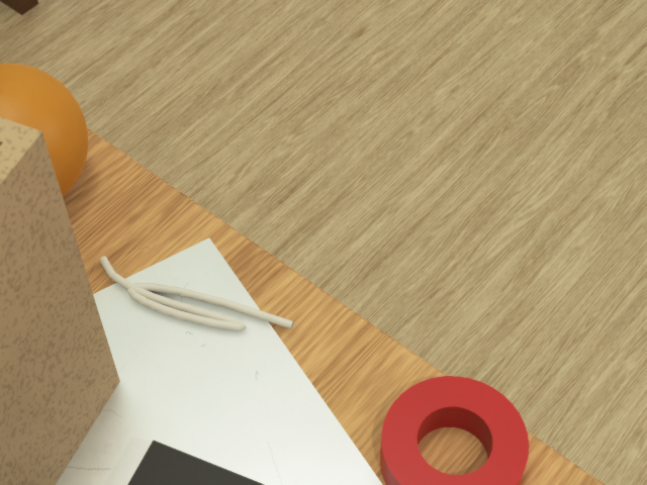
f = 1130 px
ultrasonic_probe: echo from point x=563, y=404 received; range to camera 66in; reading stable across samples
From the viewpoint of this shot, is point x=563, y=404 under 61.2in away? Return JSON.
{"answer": false}
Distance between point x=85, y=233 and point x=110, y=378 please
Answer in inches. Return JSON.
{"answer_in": 4.2}
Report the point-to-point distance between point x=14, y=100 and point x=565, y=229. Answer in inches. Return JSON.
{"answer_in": 54.7}
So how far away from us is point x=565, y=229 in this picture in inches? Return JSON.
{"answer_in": 73.6}
